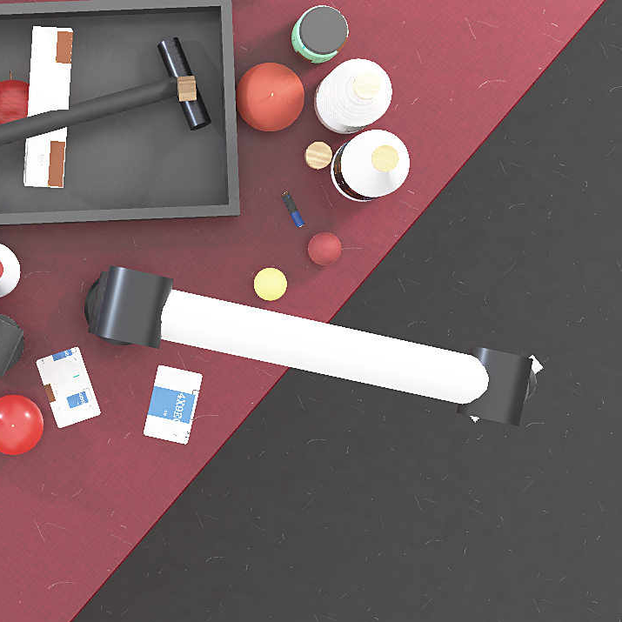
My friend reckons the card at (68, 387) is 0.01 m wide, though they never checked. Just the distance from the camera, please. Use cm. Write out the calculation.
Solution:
Physical span ≈ 5.3 cm
Edge pixels: (47, 394), (89, 380)
Span in the image = √((89 - 47)² + (394 - 380)²) = 44 px
Focal length ≈ 3450 px
Distance = focal length · physical span / span in the image = 3450 · 5.3 / 44 = 415.6 cm
